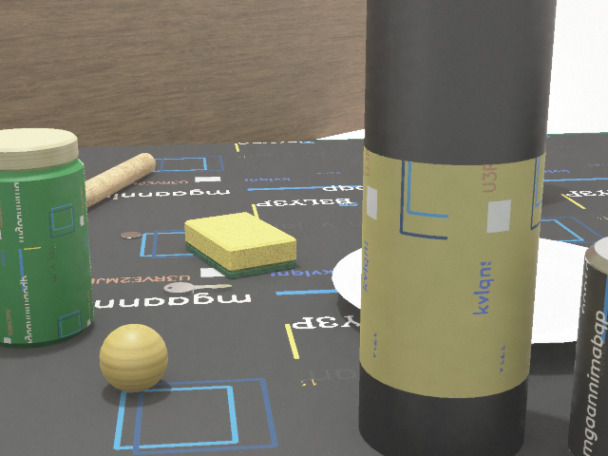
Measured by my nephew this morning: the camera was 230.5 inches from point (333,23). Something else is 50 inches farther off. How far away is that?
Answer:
280.5 inches
